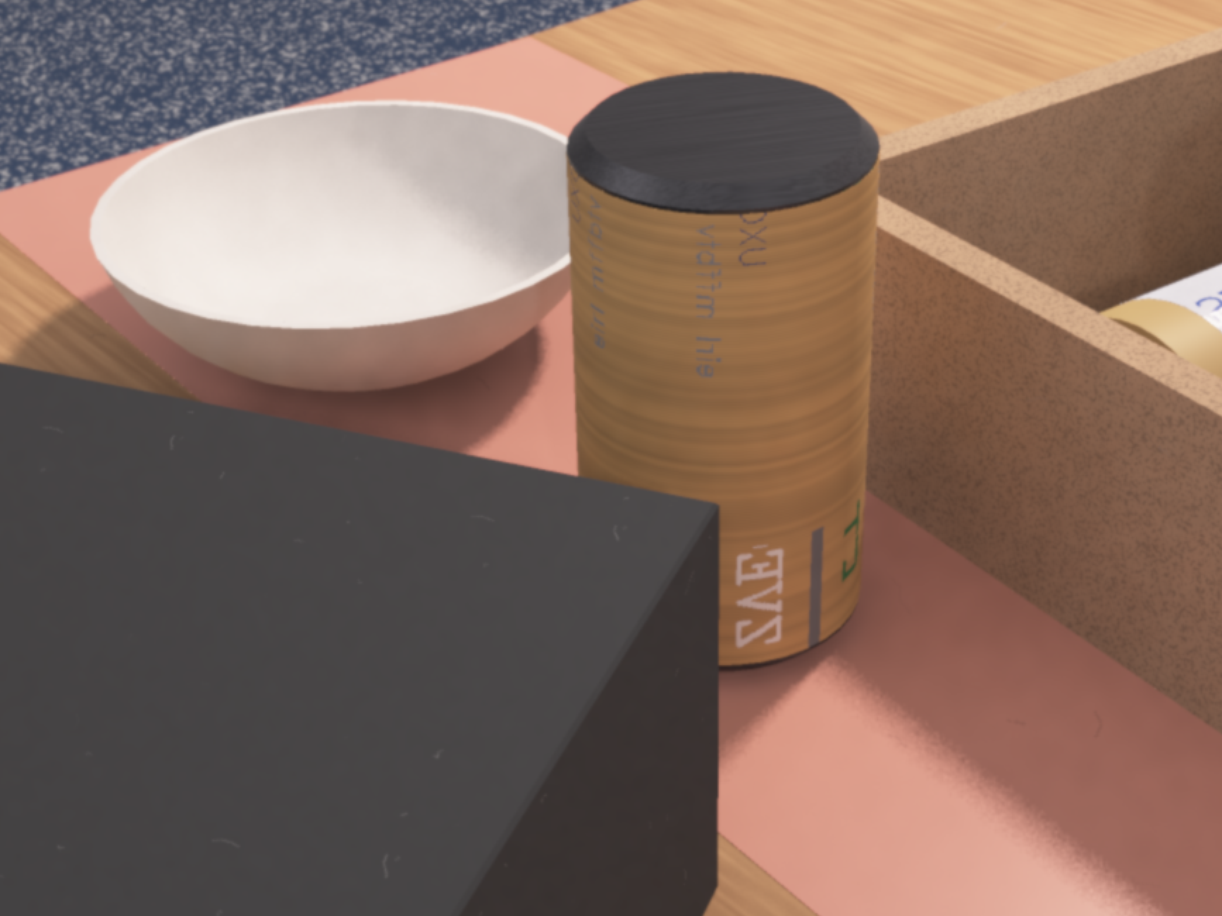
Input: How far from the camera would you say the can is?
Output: Approximately 45.1 centimeters.
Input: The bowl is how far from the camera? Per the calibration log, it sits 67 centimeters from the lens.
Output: The camera is 67 centimeters from the bowl.
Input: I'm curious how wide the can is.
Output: 6.4 centimeters
